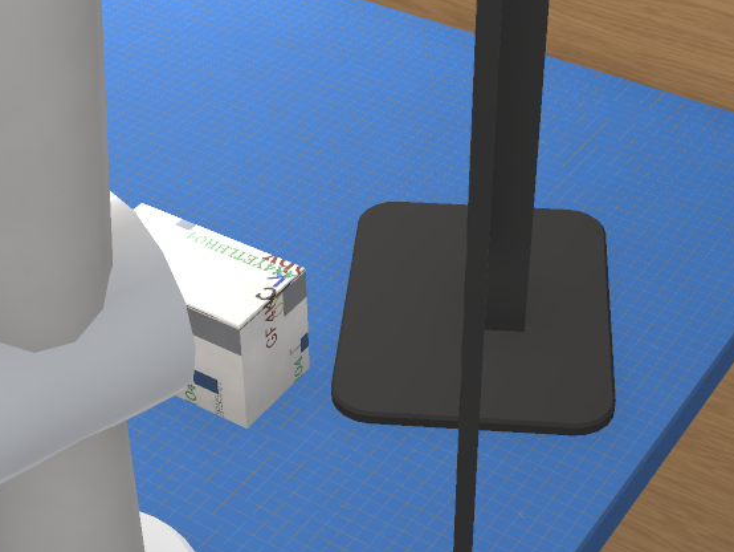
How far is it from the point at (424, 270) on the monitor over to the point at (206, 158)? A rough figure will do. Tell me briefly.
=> Around 22 cm.
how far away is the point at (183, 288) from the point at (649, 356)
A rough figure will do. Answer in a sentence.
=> My estimate is 29 cm.
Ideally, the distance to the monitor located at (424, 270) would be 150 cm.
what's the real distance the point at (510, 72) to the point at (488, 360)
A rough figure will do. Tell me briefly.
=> Somewhere around 19 cm.
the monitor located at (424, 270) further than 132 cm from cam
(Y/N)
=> N
